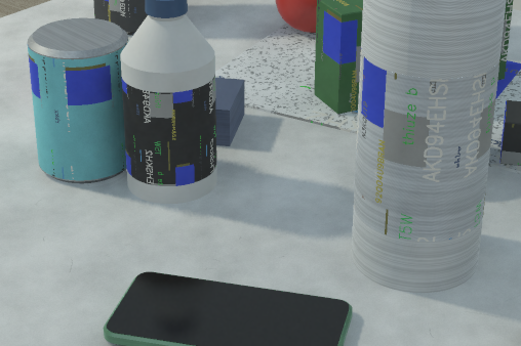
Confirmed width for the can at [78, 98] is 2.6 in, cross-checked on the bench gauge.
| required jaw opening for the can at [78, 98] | 2.6 in |
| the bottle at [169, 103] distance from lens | 30.6 in |
